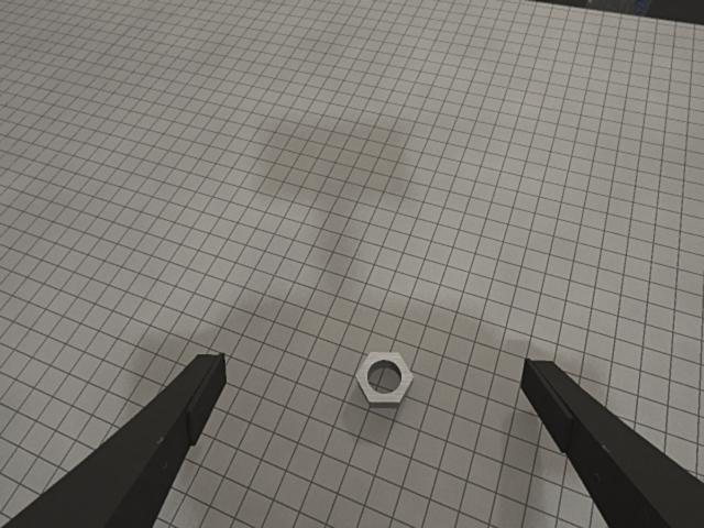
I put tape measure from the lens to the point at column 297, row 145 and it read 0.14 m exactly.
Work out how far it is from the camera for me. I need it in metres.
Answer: 0.14 m
